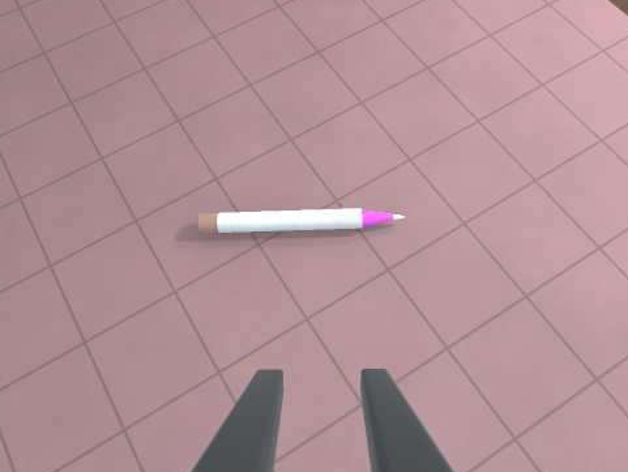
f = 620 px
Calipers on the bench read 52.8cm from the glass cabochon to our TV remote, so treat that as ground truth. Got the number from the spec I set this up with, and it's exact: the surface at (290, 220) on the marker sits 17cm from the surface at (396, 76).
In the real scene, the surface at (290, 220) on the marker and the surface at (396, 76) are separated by 17cm, point to point.
